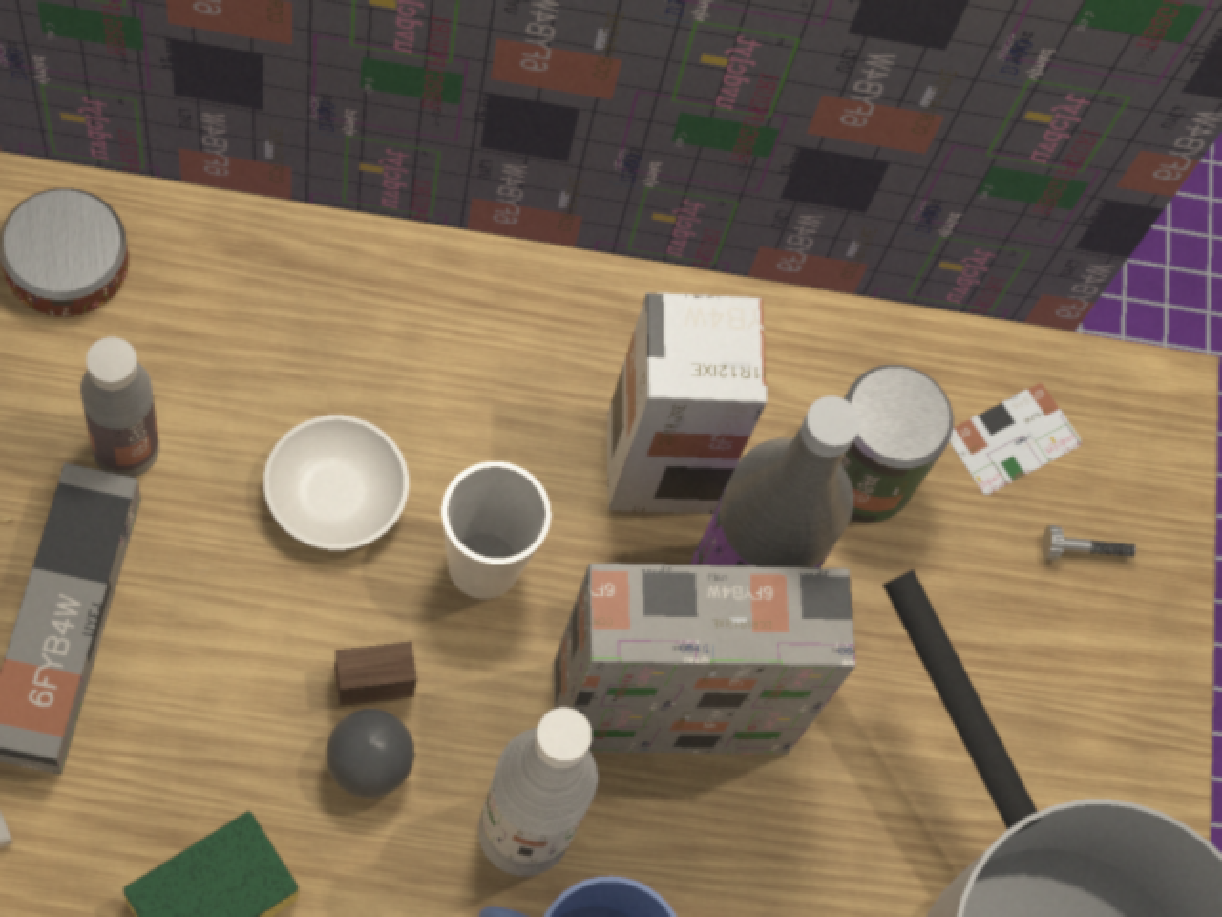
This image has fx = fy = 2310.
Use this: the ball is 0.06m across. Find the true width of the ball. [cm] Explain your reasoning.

Physical span = 6.0 cm (from the question)
So the width is 6.0 cm.
